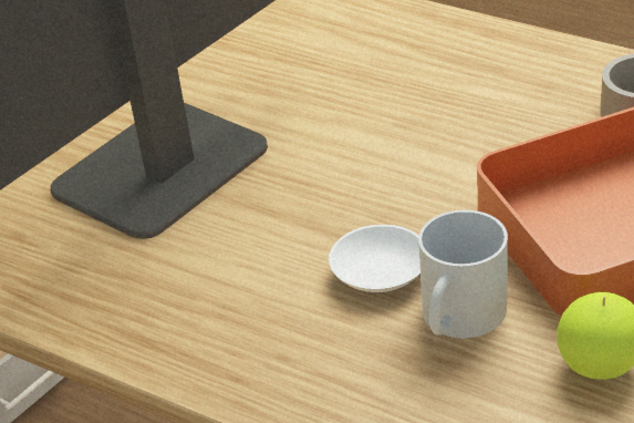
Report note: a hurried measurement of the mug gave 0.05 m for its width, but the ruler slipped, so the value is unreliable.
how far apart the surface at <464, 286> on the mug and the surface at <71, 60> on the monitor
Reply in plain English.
They're about 0.48 m apart.

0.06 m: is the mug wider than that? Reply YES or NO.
YES

